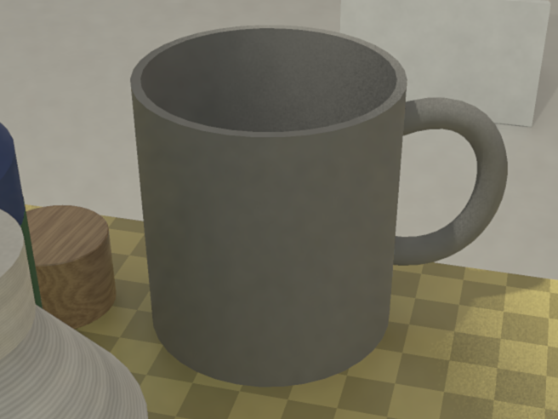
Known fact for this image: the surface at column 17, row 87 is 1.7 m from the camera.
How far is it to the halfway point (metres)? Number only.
0.85
